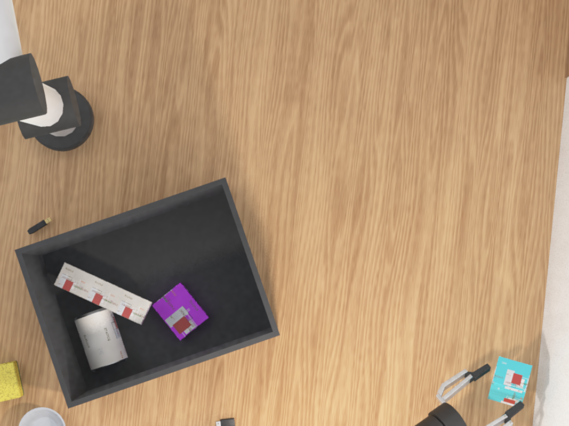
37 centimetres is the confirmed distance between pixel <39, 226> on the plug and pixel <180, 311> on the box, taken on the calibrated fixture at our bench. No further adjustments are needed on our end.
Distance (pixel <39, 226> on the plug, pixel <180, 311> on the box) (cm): 37
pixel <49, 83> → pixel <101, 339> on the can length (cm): 57
